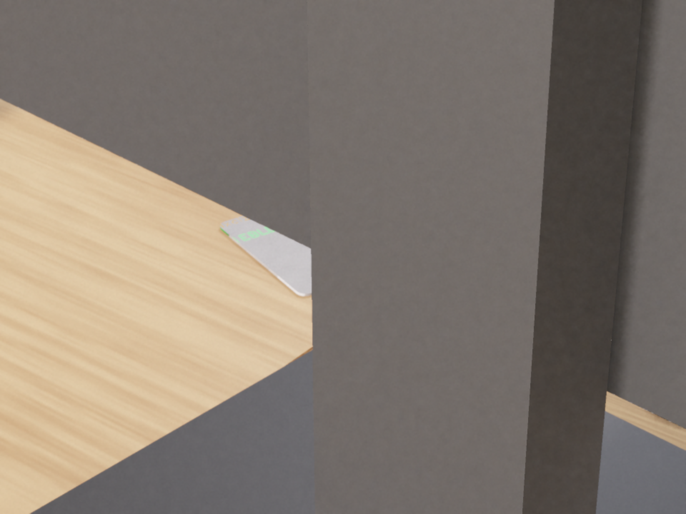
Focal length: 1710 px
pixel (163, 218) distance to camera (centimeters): 57.2
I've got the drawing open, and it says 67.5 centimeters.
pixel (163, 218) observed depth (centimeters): 67.5
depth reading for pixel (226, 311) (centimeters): 61.5
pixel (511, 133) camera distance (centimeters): 33.8
